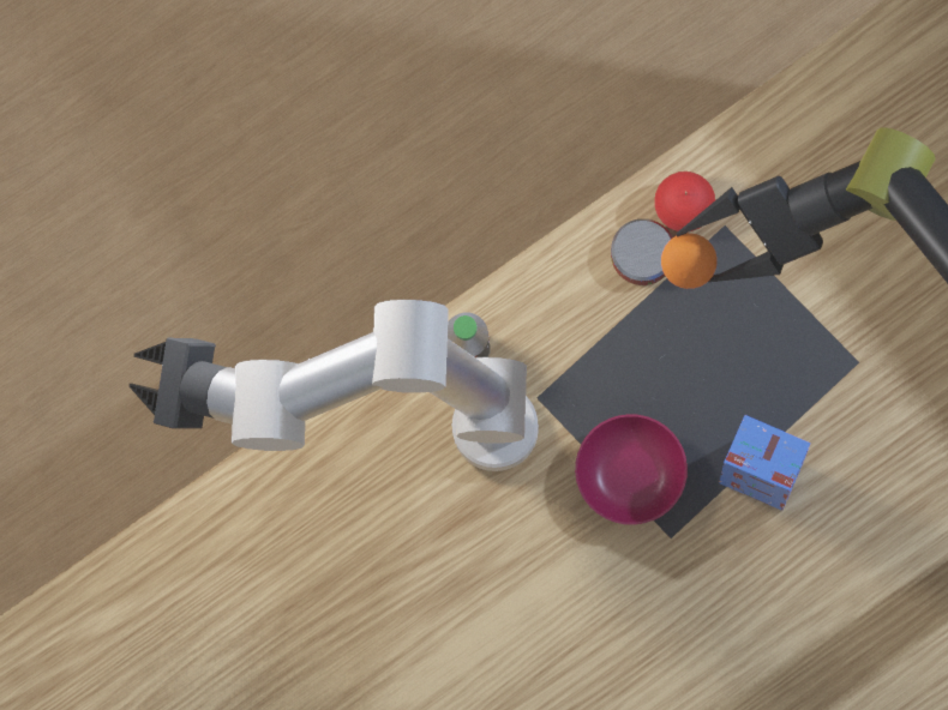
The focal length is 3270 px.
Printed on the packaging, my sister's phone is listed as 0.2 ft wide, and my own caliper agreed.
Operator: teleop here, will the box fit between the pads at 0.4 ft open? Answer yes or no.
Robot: Yes.
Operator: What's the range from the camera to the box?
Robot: Close to 13.6 ft.
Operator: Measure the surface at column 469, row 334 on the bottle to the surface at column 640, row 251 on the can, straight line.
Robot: ~0.9 ft
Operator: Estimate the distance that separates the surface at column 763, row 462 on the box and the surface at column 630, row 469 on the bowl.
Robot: approx 0.7 ft
